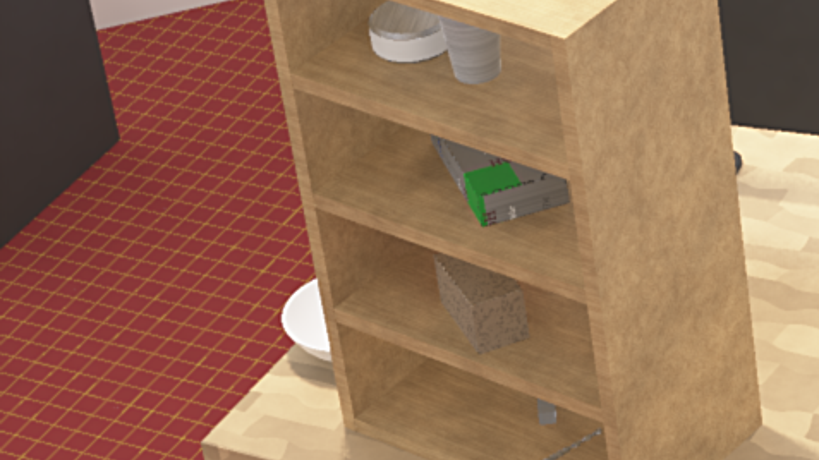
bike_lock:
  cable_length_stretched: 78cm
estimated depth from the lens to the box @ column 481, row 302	370cm
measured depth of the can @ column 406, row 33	364cm
